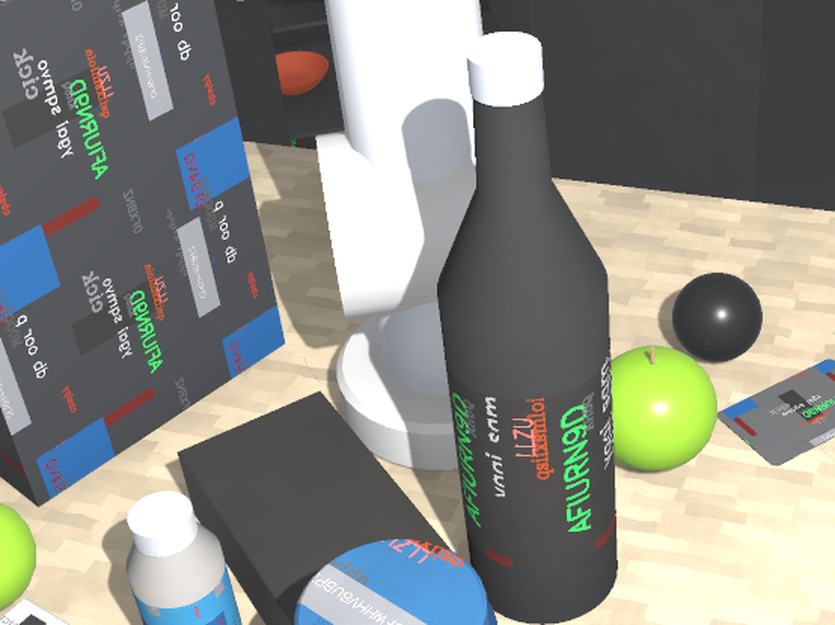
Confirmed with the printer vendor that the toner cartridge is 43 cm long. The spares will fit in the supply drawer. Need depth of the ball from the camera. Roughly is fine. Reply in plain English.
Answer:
It's 87 cm away.
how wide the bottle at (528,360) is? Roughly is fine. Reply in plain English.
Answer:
Close to 7 cm.
